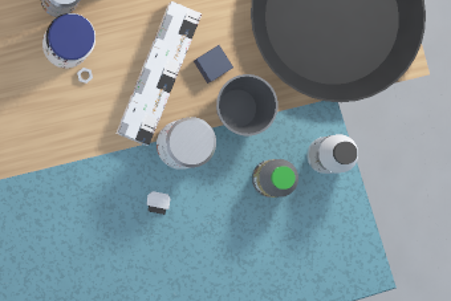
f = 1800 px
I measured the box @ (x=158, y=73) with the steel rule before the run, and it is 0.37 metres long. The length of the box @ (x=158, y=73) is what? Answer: No need to estimate: it's 0.37 metres.
